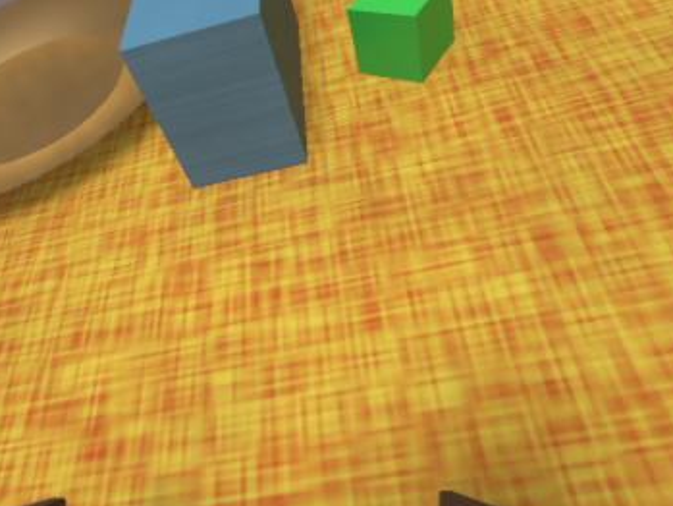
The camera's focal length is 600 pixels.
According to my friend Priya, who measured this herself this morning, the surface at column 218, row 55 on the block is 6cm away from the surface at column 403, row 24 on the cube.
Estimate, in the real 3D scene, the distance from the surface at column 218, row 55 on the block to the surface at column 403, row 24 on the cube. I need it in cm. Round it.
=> 6cm, going by the figure you gave.
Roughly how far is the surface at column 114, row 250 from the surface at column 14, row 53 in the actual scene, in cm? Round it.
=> It comes to 15cm.
